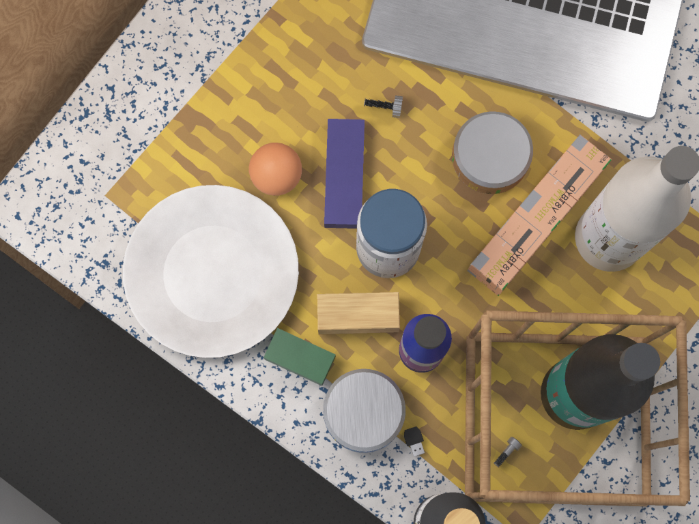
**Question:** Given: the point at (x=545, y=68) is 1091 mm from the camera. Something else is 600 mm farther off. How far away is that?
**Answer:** 1691 mm.

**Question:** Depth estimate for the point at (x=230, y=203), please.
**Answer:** 1064 mm.

